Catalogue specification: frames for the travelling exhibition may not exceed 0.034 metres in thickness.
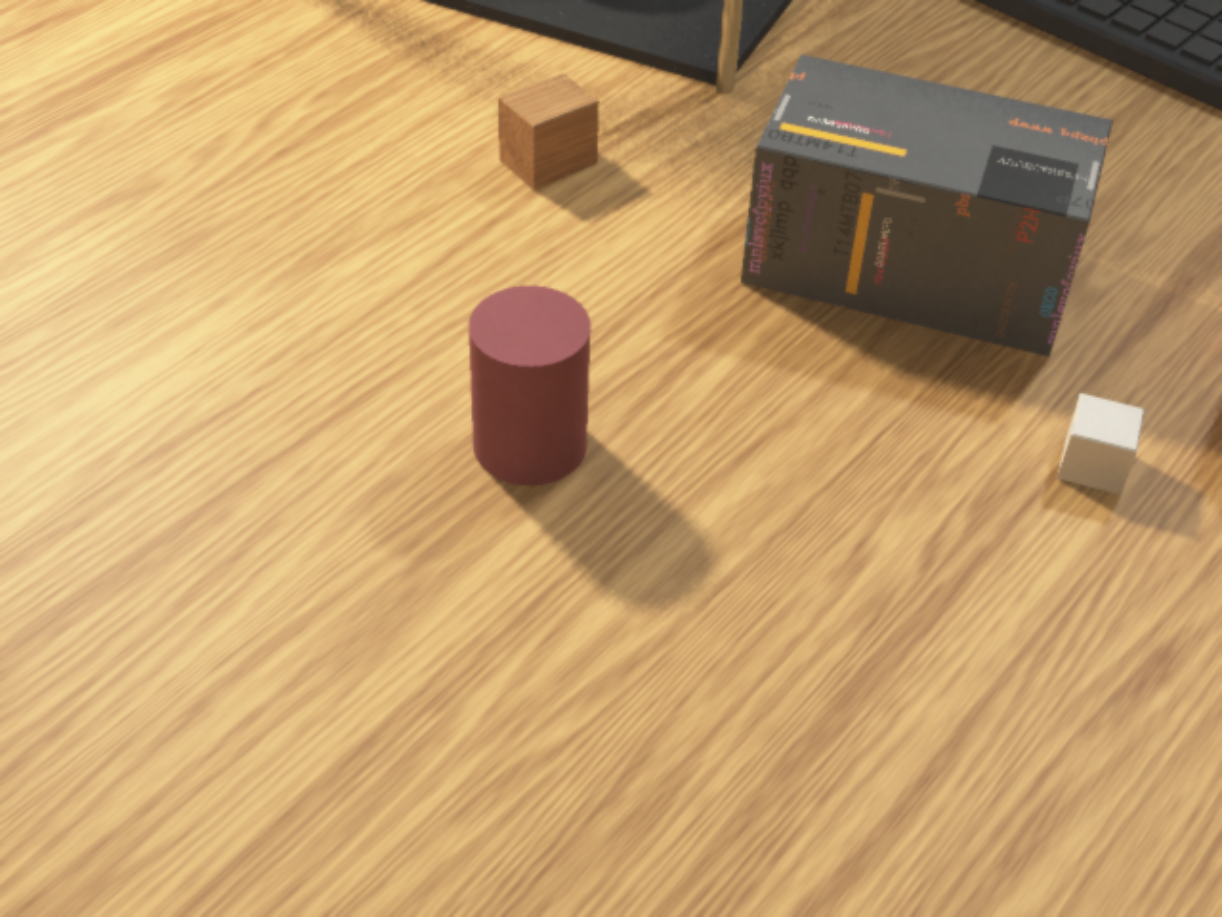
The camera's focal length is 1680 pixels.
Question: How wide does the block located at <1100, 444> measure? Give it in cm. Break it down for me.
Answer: Depth ≈ 60.5 cm
Edge pixels: (1068, 435), (1135, 452)
Size in pixels = √((1135 − 1068)² + (452 − 435)²) = 69 px
Real size = depth × size in pixels ÷ focal length = 60.5 × 69 ÷ 1680 = 2.5 cm
